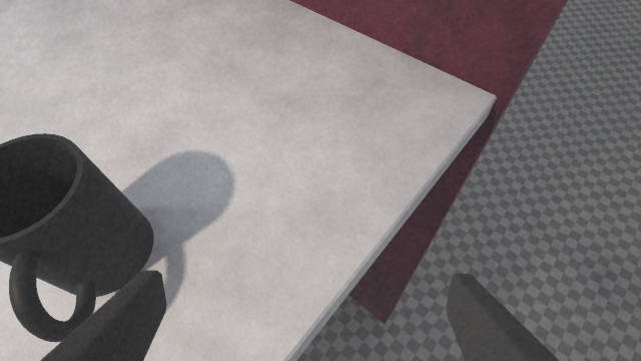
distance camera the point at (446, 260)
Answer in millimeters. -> The depth is 1211 millimeters.
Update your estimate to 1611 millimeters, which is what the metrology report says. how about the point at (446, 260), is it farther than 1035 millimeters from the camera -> Yes
